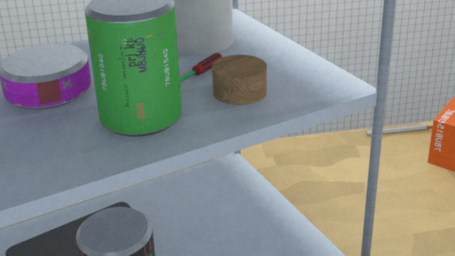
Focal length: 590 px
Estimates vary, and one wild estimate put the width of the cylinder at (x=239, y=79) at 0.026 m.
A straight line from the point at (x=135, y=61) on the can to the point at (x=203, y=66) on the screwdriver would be 0.145 m long.
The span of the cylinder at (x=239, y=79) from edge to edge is 0.05 m.
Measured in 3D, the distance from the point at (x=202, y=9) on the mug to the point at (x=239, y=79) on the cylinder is 0.127 m.
